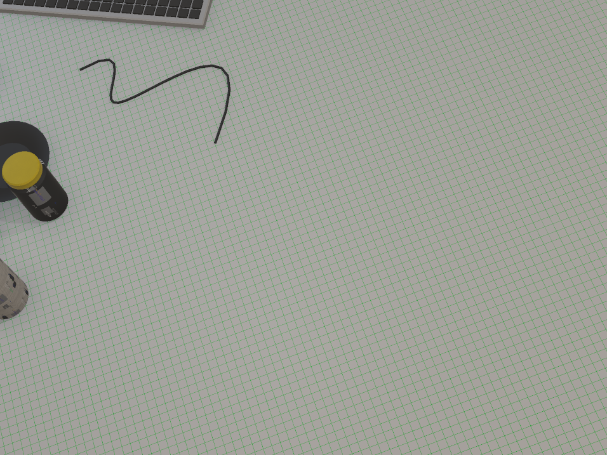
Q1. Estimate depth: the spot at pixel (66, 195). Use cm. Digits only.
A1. 161

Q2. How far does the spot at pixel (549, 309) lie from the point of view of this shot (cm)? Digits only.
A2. 144

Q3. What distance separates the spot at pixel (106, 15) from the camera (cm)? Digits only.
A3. 174

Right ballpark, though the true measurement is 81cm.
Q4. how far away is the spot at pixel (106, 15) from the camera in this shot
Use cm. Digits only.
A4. 81

